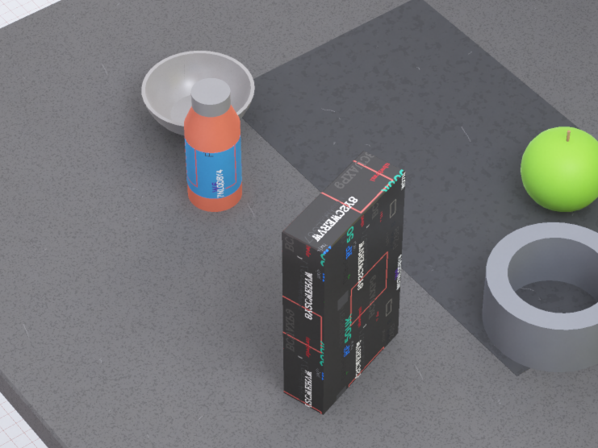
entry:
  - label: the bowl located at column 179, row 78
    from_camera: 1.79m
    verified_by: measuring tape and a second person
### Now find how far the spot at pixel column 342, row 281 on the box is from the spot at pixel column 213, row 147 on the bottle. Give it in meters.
Measured point to point, the spot at pixel column 213, row 147 on the bottle and the spot at pixel column 342, row 281 on the box are 0.22m apart.

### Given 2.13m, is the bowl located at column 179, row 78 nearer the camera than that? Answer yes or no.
yes

